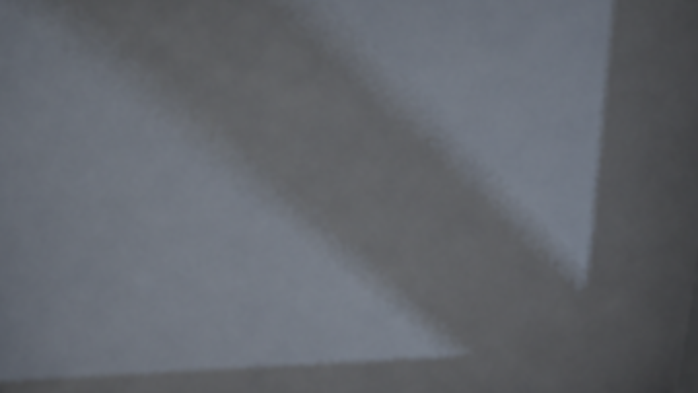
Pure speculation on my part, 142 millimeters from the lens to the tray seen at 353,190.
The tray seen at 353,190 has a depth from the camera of 257 millimeters.
